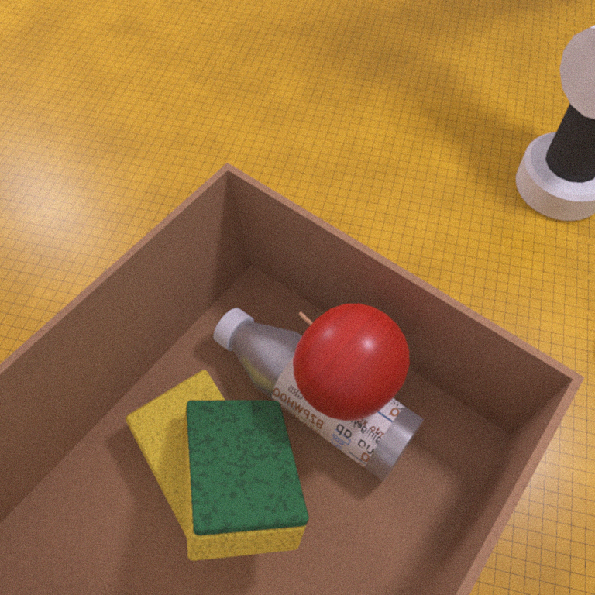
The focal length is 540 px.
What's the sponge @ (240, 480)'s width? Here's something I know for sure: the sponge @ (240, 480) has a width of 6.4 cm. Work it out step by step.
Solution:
Physical size ≈ 6.4 cm (as stated)
There's nothing to calculate: the width is 6.4 cm.
